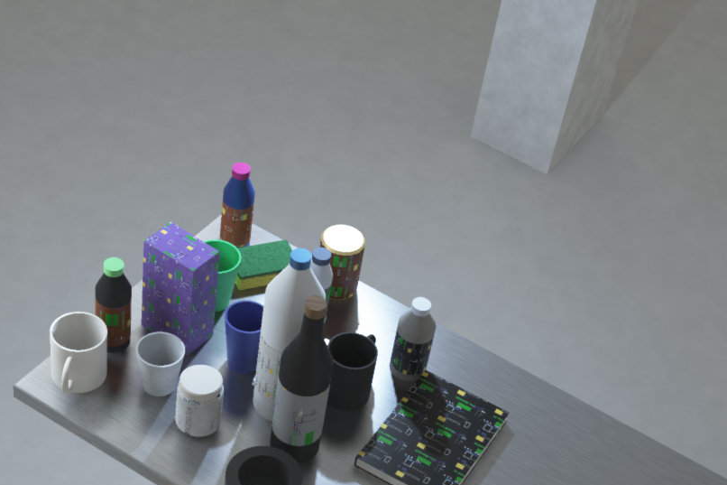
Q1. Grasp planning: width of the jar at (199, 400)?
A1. 0.07m

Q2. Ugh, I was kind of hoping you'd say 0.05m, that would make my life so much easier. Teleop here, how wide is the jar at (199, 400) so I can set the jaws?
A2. 0.07m

